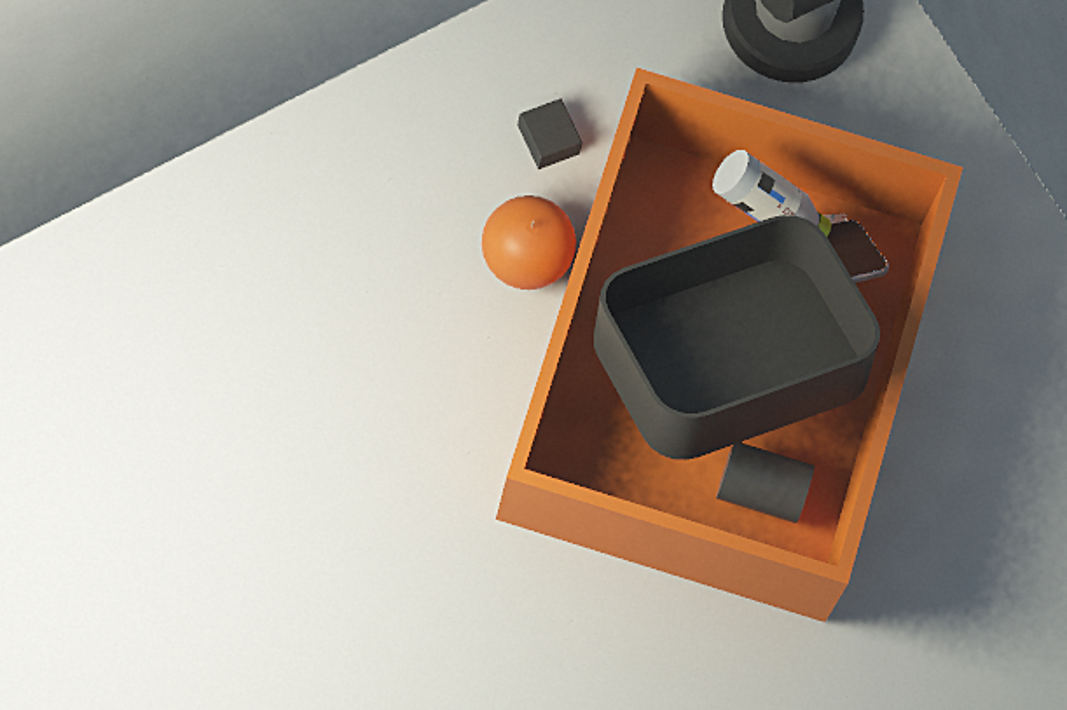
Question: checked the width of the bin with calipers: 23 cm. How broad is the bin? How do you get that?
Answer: Physical span = 23.0 cm (from the question)
There's nothing to calculate: the width is 23.0 cm.
